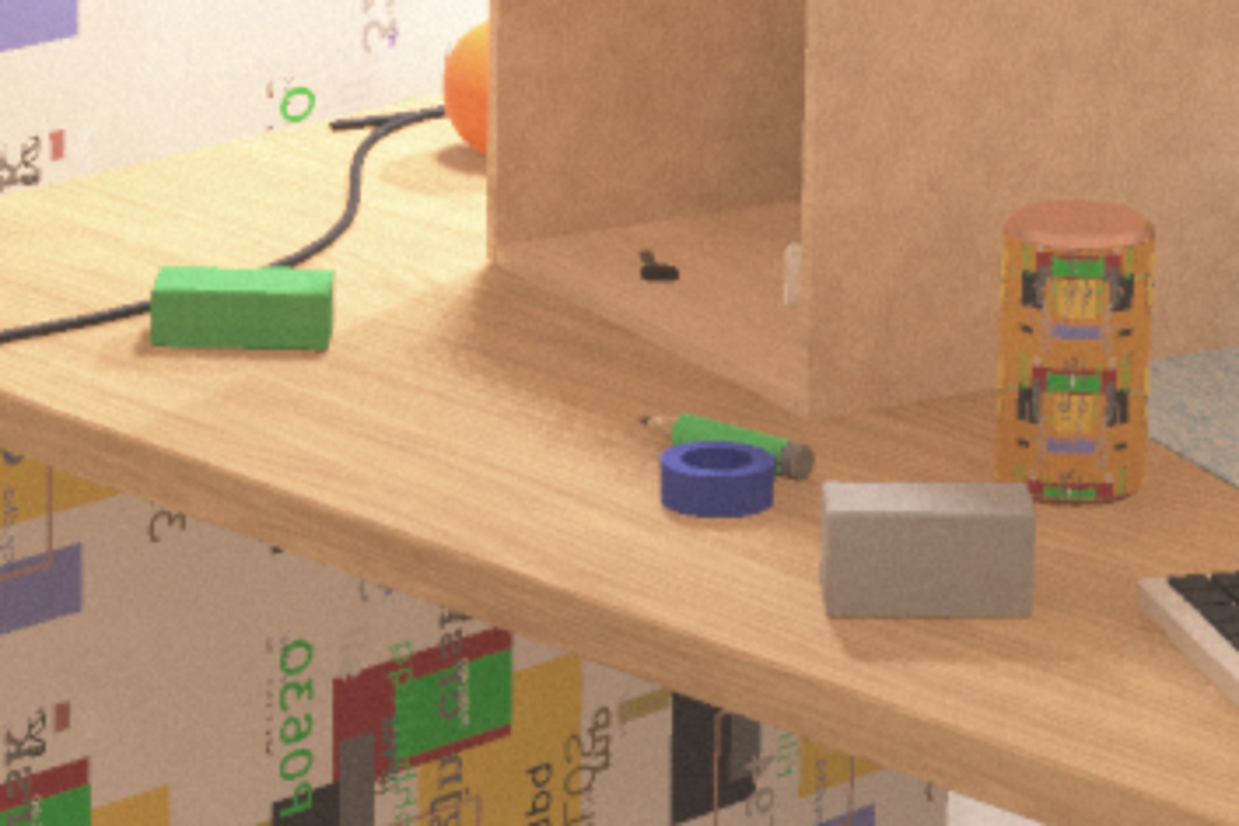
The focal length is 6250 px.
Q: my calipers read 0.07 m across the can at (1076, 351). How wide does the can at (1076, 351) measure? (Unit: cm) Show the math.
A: Real size ≈ 7.0 cm (as stated)
Answer: 7.0 cm
